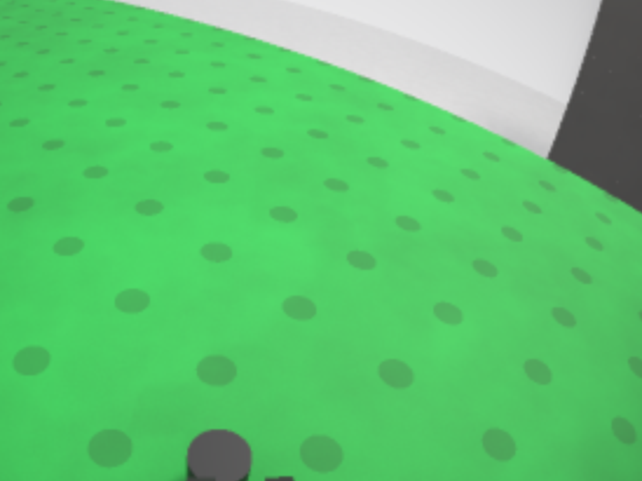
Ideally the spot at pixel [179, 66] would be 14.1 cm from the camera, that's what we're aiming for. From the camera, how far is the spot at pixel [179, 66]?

39.8 cm.

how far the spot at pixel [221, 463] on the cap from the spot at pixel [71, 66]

36.6 cm.

